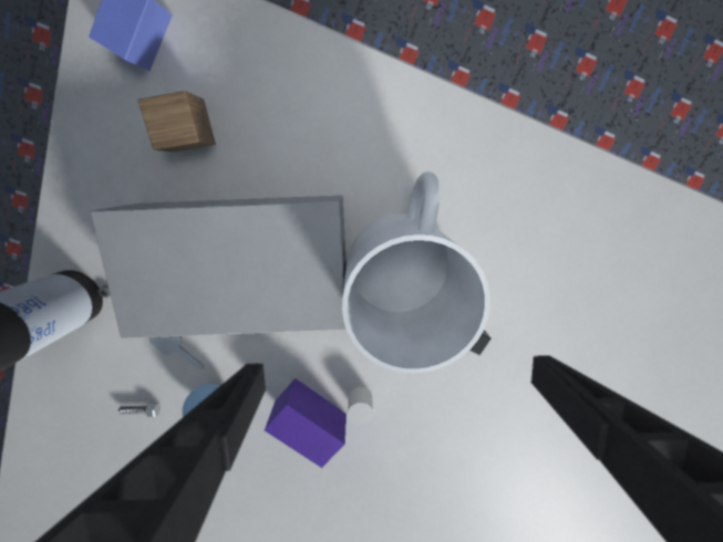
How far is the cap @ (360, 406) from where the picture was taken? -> 13.2in.
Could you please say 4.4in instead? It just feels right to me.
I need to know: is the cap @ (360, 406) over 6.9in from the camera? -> Yes.
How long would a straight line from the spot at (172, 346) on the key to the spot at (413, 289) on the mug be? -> 9.1in.
